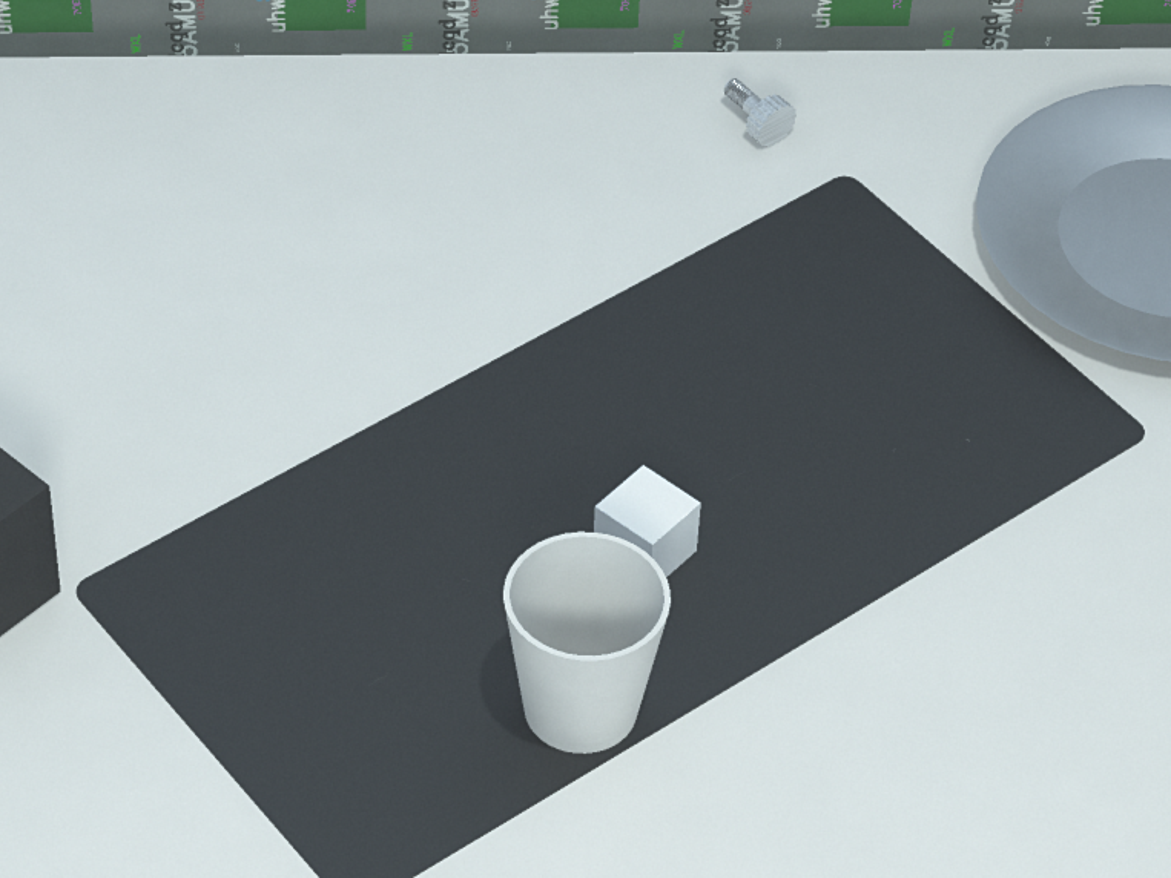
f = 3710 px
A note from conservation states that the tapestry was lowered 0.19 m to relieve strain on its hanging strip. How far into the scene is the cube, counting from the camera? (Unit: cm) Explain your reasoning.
Real span: about 5.5 cm
Edges: (611, 493), (696, 548)
Span in pixels = sqrt((696 - 611)^2 + (548 - 493)^2) = 101 px
Distance from the camera = focal length * real span / span in pixels = 3710 * 5.5 / 101 = 202.0 cm
